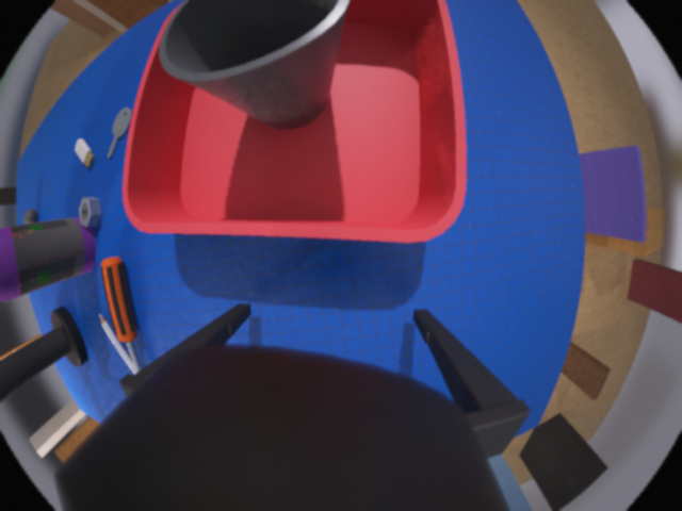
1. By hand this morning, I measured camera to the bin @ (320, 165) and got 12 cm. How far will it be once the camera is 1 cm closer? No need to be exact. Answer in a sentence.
Going by the figure you gave, it's 11 cm.
